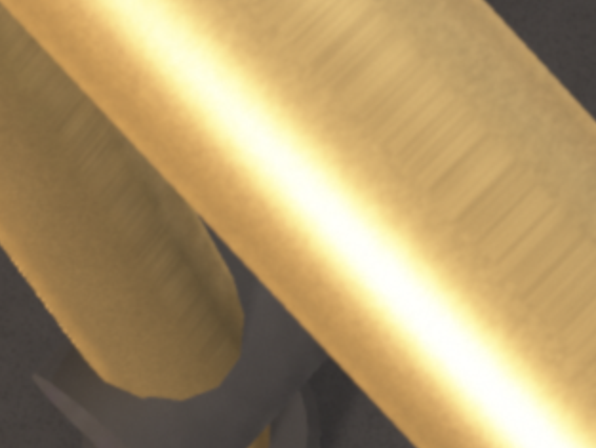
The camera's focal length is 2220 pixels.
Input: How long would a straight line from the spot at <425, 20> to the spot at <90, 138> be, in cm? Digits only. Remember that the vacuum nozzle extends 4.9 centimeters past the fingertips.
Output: 22
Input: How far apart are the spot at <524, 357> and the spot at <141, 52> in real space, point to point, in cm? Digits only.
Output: 5.5
